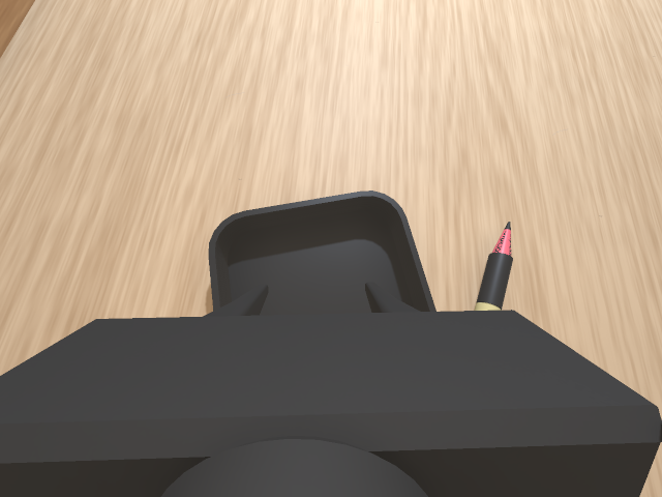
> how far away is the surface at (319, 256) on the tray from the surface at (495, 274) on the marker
About 5.9 inches.
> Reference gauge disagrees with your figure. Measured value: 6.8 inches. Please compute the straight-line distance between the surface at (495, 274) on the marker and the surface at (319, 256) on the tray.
6.8 inches.
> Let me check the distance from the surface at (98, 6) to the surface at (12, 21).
About 3.8 inches.
